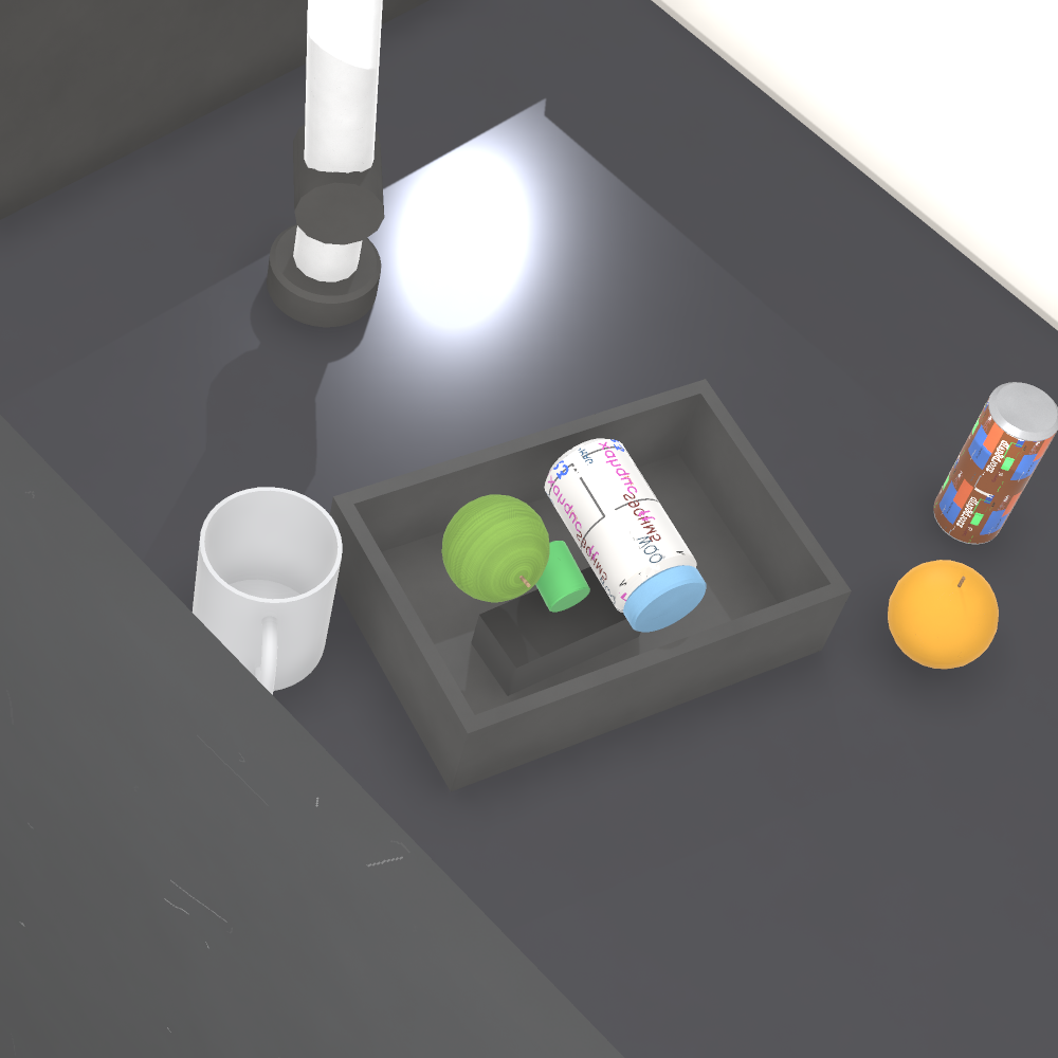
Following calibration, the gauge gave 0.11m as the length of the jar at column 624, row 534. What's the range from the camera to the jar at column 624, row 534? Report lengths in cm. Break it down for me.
Actual size = 11.0 cm (your figure)
Endpoints: (571, 448), (677, 619)
Size in the image = √((677 - 571)² + (619 - 448)²) = 201 px
Focal length ≈ 2320 px
Distance = focal length · actual size / size in the image = 2320 · 11.0 / 201 = 127.0 cm
